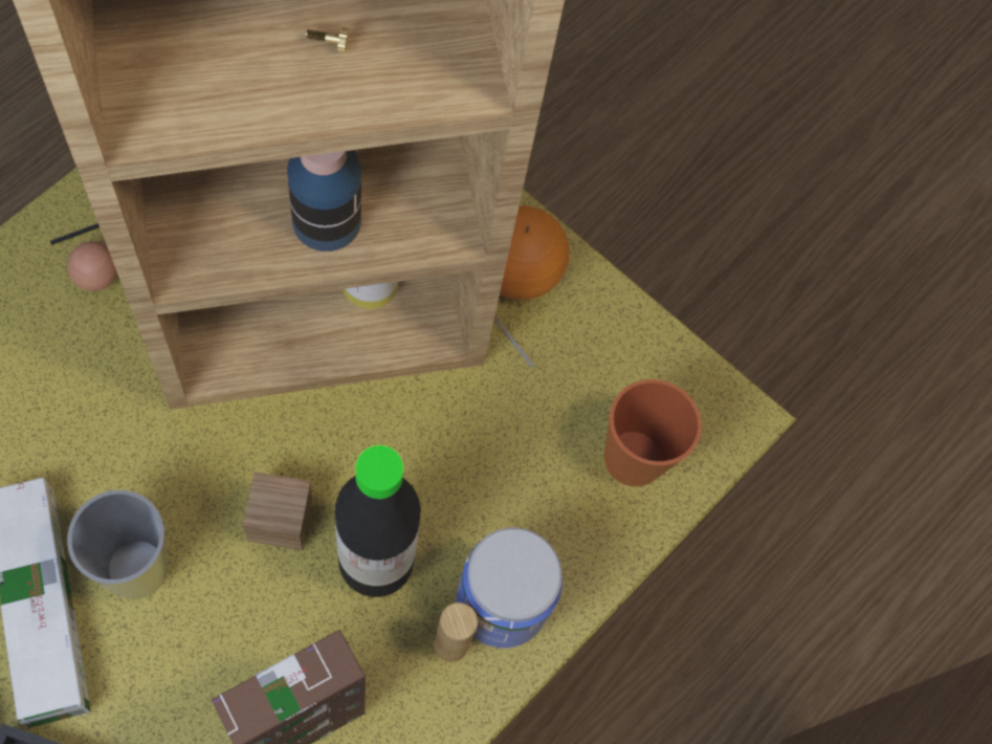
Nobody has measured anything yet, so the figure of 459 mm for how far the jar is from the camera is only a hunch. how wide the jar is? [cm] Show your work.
Distance ≈ 91.4 cm
Endpoints: (462, 572), (555, 603)
Size in the image = sqrt((555 - 462)^2 + (603 - 572)^2) = 98 px
Focal length ≈ 1290 px
Physical size = distance * size in the image / focal length = 91.4 * 98 / 1290 = 6.9 cm
